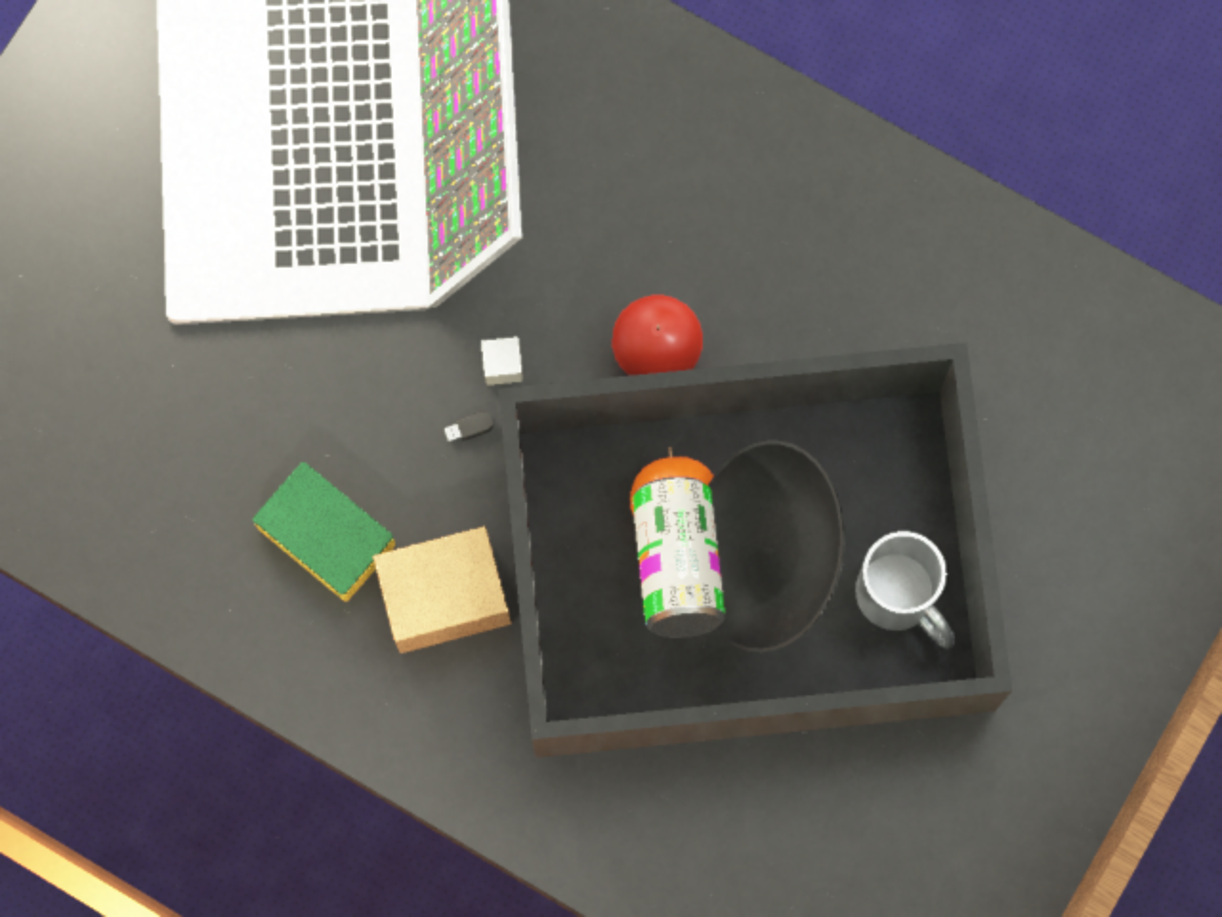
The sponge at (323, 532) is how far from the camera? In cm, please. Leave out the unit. 268
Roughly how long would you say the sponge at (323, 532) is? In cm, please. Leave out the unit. 11
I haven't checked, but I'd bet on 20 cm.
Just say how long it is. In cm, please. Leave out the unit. 11
